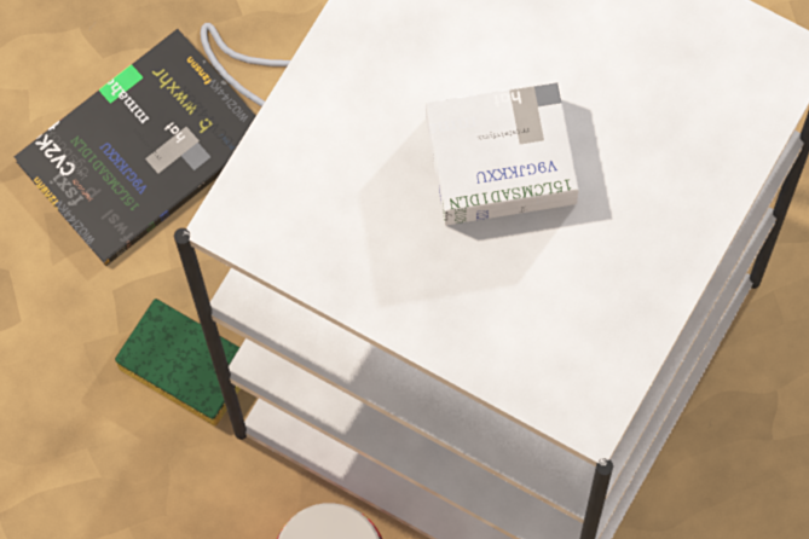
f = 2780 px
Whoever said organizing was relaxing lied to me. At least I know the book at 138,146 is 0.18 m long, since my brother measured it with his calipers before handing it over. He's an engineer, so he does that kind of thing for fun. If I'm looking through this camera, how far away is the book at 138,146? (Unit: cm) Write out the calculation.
Real size = 18.0 cm (your figure)
Edges: (60, 211), (224, 80)
Size in the image = √((224 - 60)² + (211 - 80)²) = 210 px
Depth = focal length · real size / size in the image = 2780 · 18.0 / 210 = 238.3 cm
